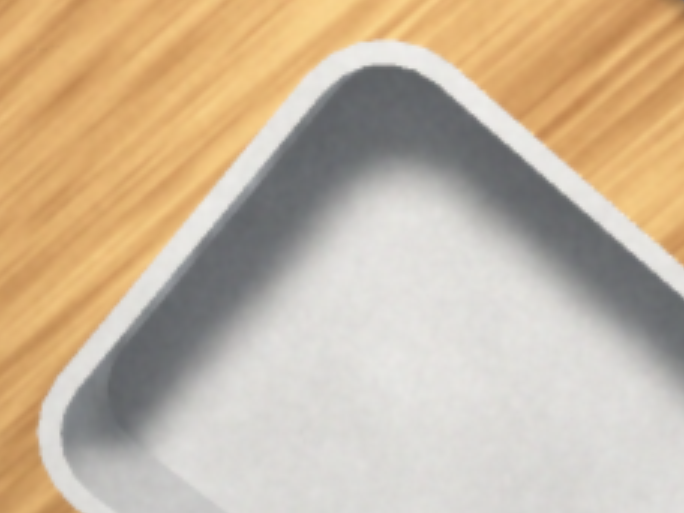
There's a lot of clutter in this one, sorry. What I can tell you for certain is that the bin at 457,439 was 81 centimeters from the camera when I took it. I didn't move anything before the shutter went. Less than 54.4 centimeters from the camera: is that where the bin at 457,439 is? no
